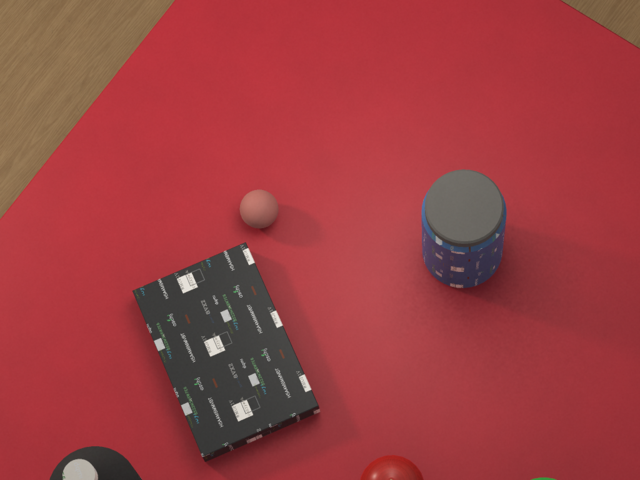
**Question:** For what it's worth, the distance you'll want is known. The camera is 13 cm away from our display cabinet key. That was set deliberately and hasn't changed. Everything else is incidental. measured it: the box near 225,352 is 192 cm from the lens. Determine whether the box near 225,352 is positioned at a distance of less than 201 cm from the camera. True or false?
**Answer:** True

